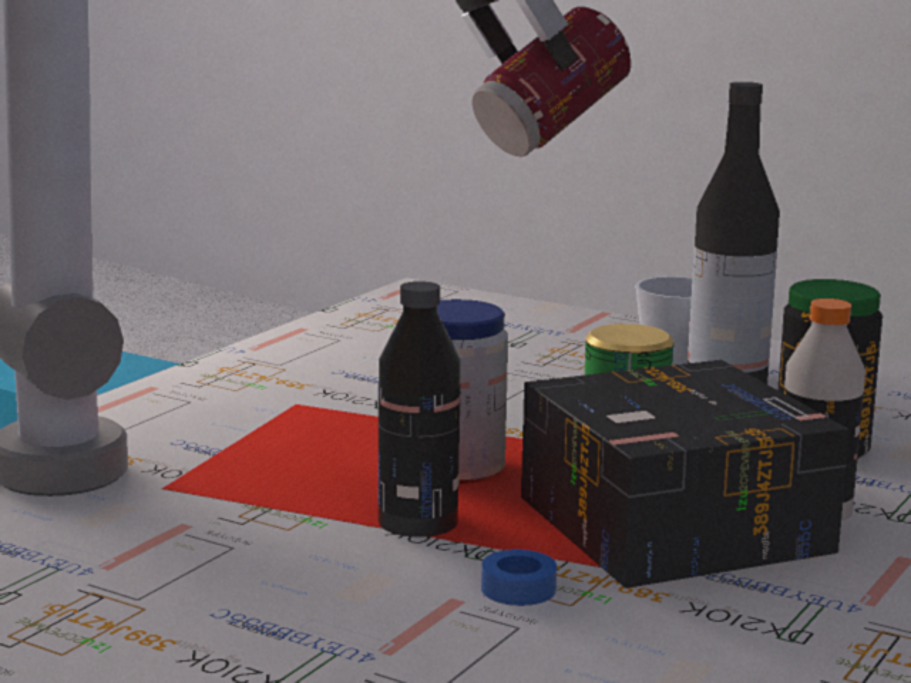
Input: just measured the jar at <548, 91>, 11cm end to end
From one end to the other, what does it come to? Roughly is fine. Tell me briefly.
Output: According to the information above, 11cm.
